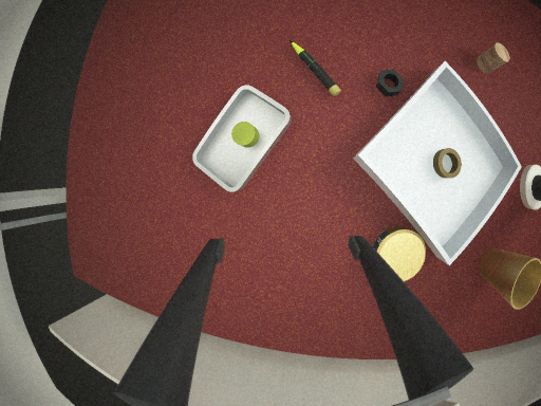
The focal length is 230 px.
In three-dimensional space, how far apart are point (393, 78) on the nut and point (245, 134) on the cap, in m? approx. 0.254 metres
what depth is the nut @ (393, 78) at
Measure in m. approx. 0.301 metres
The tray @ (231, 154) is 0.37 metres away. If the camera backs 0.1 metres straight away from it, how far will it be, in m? 0.47 metres
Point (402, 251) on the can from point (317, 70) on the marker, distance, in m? approx. 0.301 metres
